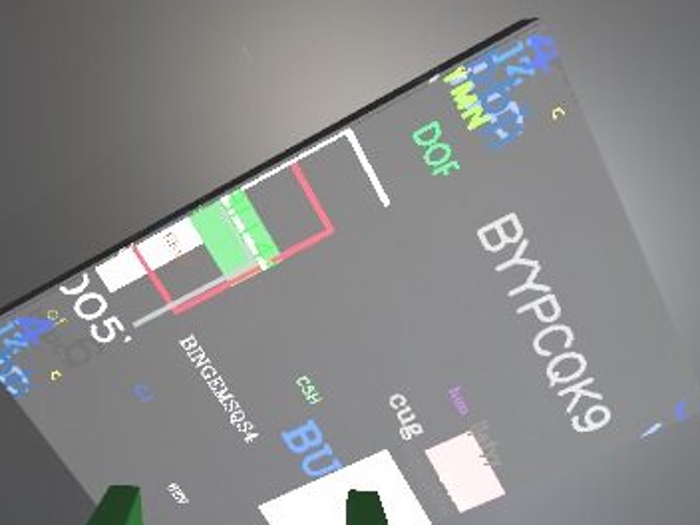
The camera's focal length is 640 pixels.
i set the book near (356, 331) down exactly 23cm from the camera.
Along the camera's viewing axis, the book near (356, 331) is 23cm out.
